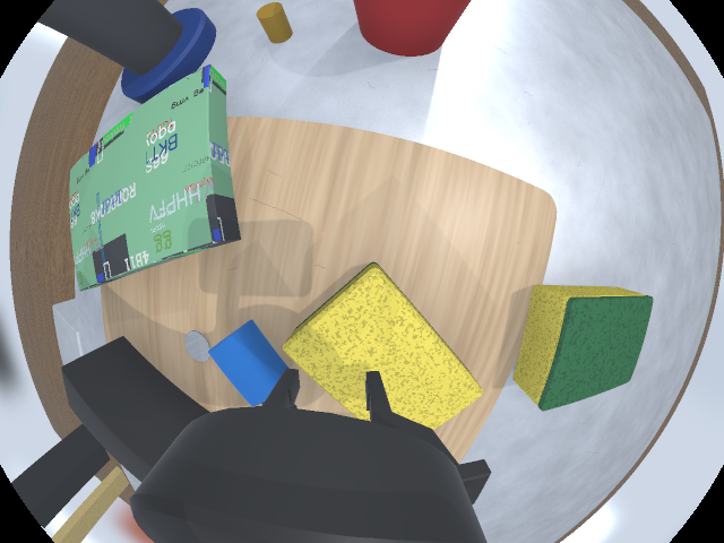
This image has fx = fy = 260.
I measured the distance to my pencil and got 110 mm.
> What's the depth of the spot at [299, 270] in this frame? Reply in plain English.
Somewhere near 136 mm.
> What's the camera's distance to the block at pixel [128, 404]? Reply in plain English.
Maybe 104 mm.
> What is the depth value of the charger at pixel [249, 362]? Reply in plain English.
116 mm from the camera.
